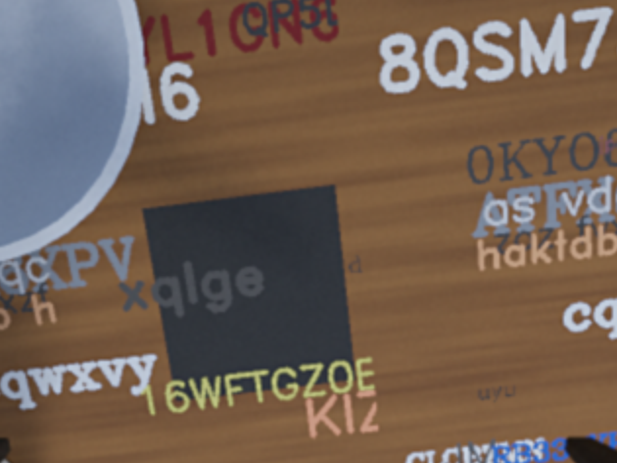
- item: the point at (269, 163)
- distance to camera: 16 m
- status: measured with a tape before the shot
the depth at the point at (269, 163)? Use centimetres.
About 15.8 centimeters, going by the photo. Is 16 m a typo?
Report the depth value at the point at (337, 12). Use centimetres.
15.5 centimeters.
